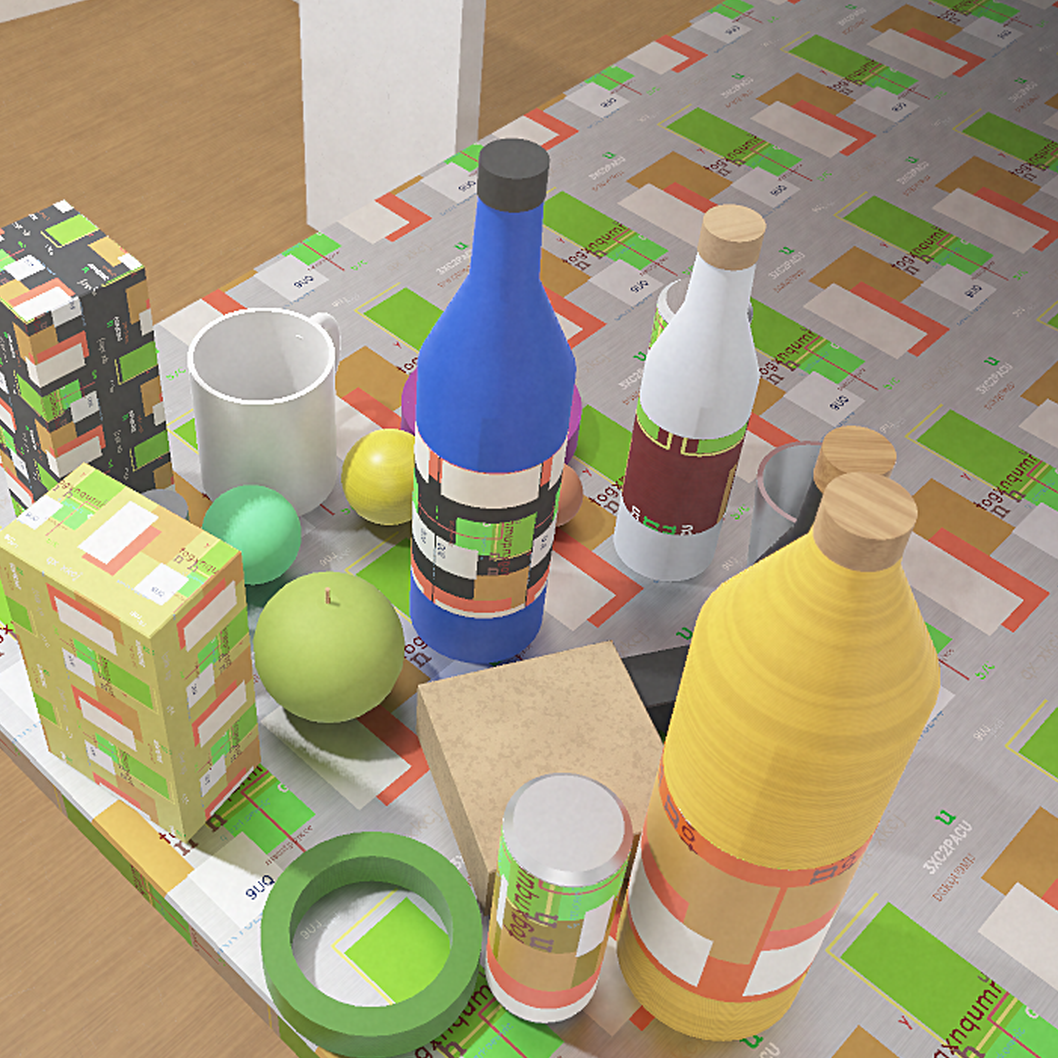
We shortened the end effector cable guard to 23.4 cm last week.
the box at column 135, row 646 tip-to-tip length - 19.1 cm.
